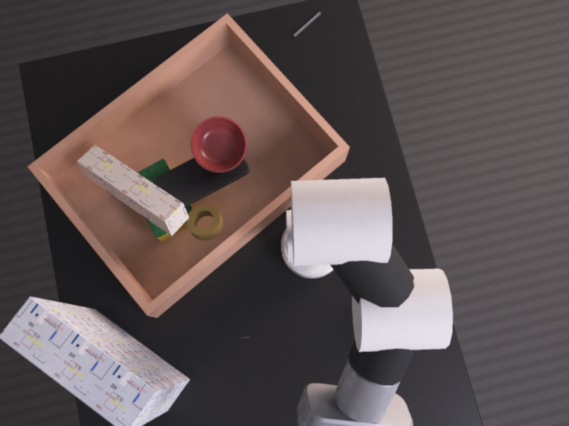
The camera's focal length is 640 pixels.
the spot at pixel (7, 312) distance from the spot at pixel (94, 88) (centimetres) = 111.8
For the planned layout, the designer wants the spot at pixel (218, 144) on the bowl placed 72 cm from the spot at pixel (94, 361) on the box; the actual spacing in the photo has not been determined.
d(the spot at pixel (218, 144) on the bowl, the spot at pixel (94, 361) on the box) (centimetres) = 40.6
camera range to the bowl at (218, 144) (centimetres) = 100.8
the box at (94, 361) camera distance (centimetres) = 73.6
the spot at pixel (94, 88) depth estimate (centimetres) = 109.2
